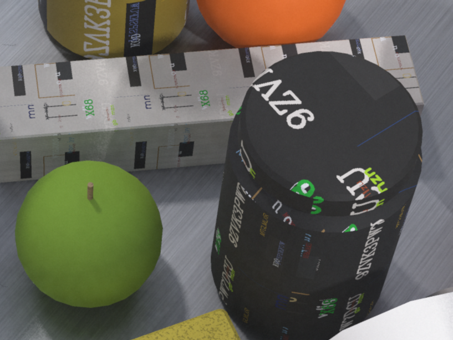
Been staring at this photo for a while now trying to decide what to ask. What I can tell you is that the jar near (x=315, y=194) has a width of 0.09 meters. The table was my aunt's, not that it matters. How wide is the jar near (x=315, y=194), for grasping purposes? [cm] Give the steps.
Physical size = 9.0 cm (your figure)
No estimate is needed, so the answer is 9.0 cm.
